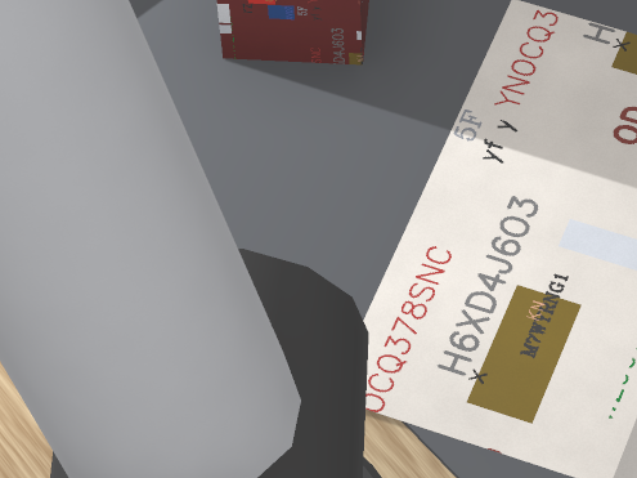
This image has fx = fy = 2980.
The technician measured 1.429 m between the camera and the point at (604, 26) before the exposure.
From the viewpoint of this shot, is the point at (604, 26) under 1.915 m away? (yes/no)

yes

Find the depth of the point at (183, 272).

approx. 1.006 m

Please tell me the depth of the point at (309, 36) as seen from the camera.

approx. 1.406 m

